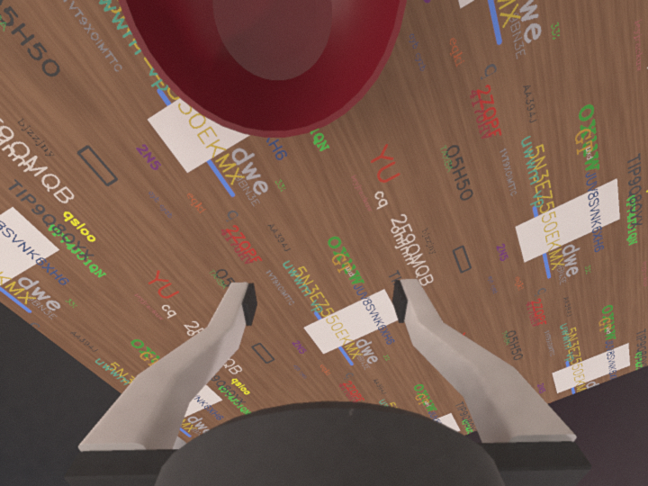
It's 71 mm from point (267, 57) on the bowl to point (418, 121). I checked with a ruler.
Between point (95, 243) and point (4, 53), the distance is 82 mm.
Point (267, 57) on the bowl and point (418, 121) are 71 mm apart.
